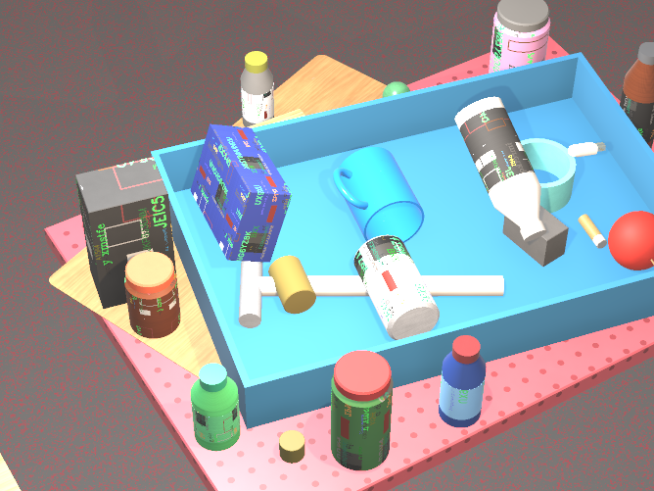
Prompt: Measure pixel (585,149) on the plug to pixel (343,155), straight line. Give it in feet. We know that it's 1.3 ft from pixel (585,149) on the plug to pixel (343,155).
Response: The answer is 1.3 ft.

